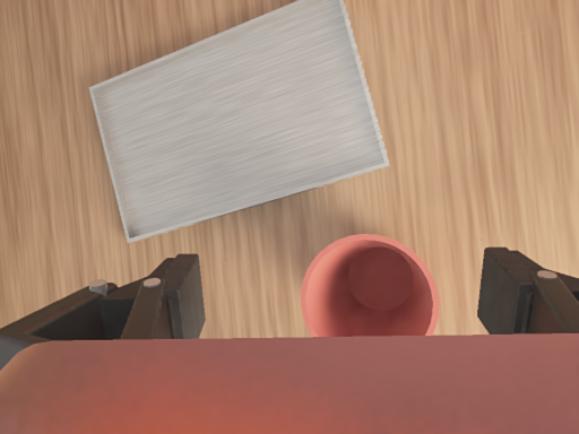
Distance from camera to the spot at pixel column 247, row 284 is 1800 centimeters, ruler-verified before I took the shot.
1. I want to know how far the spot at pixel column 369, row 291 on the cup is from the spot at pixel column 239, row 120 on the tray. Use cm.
15.9 centimeters
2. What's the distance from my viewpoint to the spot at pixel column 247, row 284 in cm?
It looks closer to 35.3 centimeters, so I'd double-check that 1800 centimeters.
